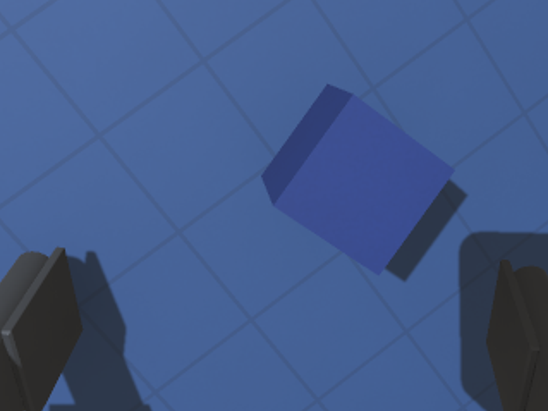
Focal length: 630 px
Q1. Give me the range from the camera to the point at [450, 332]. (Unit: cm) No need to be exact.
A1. About 14 cm.

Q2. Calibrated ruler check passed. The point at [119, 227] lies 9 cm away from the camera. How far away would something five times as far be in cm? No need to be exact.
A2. 45 cm.

